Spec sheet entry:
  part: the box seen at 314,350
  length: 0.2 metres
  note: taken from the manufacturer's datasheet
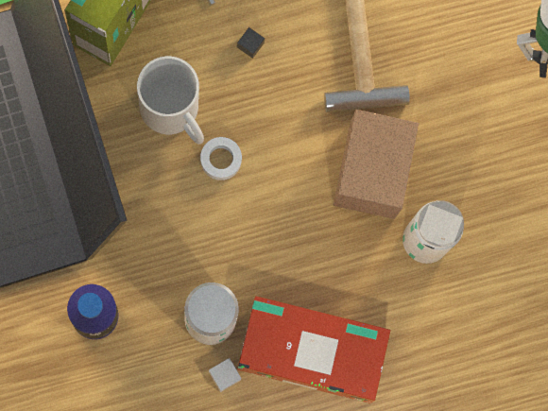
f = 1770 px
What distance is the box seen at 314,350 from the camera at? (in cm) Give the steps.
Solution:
True size ≈ 20.0 cm (as stated)
Edges: (245, 332), (382, 367)
Apparent size = sqrt((382 - 245)^2 + (367 - 332)^2) = 141 px
Distance = focal length * true size / apparent size = 1770 * 20.0 / 141 = 251.1 cm
